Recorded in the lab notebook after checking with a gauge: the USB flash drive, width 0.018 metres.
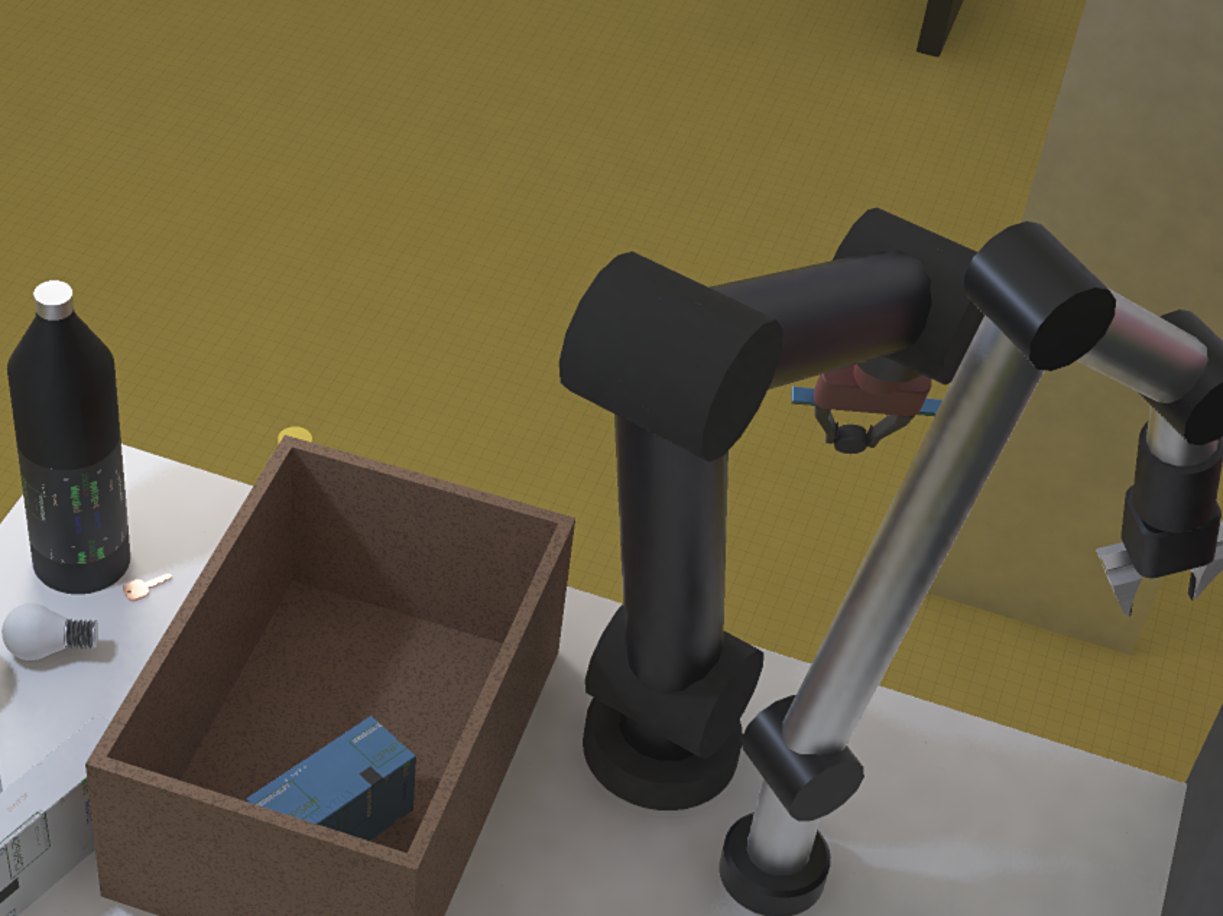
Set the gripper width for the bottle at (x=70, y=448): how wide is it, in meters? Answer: 0.08 metres
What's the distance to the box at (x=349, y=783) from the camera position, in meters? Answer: 1.75 metres
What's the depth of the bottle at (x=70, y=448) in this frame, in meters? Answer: 1.84 metres
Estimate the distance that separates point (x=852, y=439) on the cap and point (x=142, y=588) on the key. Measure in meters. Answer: 0.64 metres
